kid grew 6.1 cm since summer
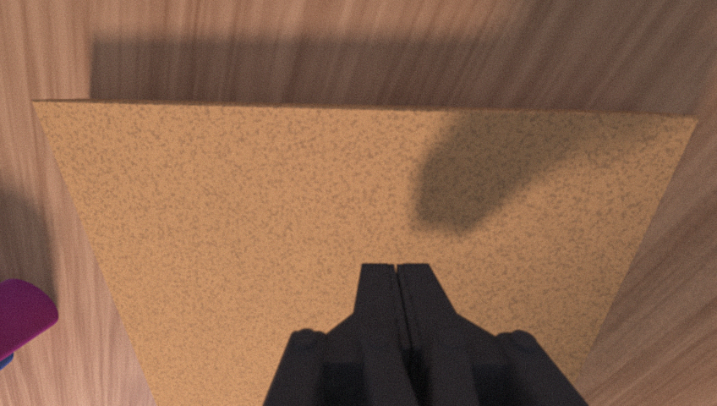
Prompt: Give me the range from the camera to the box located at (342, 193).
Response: I'd say 10.3 cm.

